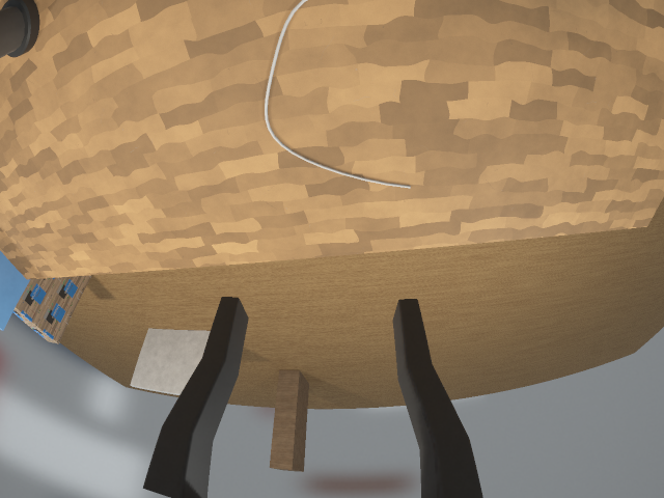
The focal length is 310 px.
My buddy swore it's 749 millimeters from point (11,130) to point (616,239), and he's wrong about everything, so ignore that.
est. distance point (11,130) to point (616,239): 2585 millimeters
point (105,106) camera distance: 295 millimeters
